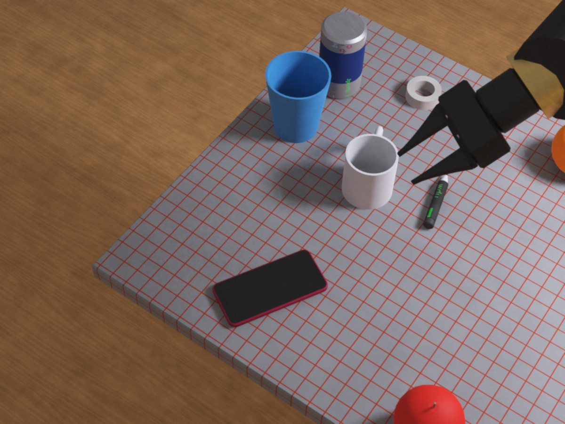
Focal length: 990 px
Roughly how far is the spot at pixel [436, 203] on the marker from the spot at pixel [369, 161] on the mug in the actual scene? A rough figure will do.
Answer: about 11 cm
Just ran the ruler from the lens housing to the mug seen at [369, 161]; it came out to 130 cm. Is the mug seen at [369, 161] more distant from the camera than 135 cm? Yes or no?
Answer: no
